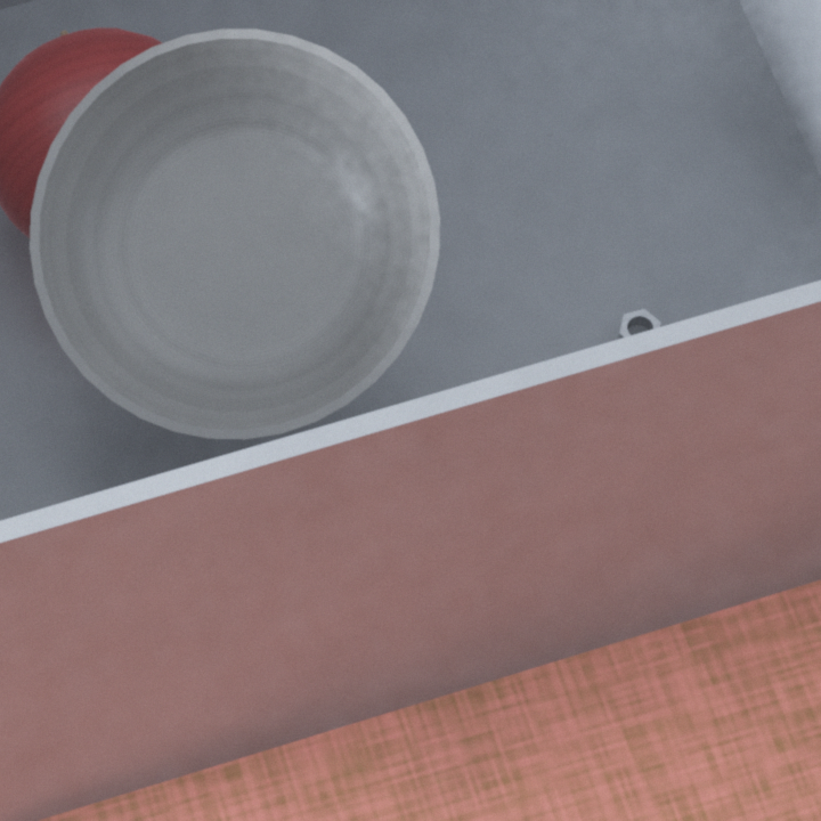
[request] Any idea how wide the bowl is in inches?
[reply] Probably around 5.1 inches.
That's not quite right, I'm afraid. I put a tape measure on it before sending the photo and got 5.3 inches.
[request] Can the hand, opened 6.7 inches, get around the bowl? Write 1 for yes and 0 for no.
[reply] 1
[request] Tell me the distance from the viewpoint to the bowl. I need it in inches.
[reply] The camera is 39.4 inches from the bowl.
